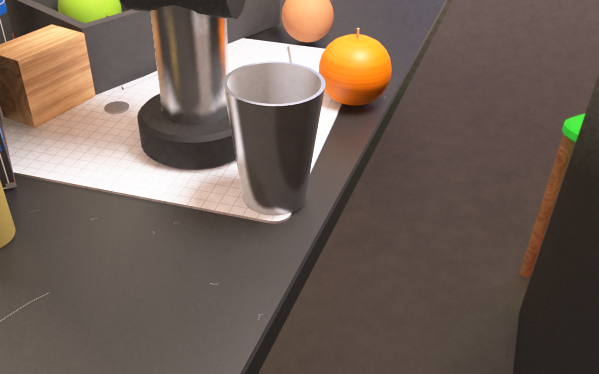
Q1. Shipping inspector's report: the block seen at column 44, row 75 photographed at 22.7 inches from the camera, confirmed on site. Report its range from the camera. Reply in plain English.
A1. Based on your figure, 22.7 inches.

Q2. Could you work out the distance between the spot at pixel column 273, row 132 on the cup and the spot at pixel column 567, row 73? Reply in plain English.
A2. Straight line: 100.7 inches.

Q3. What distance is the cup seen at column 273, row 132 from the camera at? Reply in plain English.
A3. The camera is 17 inches from the cup seen at column 273, row 132.

